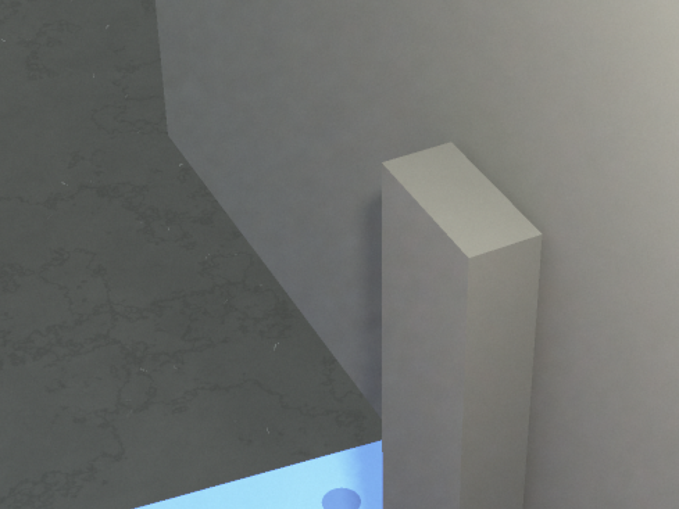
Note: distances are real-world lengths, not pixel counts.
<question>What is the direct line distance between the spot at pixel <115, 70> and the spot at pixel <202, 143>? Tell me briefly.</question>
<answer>64.1 inches or so.</answer>
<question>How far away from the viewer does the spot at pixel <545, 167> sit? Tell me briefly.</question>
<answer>Roughly 19.2 inches.</answer>
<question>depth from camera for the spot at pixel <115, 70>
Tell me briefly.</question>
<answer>It's 94 inches away.</answer>
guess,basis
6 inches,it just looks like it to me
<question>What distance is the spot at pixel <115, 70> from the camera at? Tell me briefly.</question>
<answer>I'd estimate 94 inches.</answer>
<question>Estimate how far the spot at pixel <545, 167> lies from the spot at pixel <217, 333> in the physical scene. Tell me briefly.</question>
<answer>Somewhere around 57.5 inches.</answer>
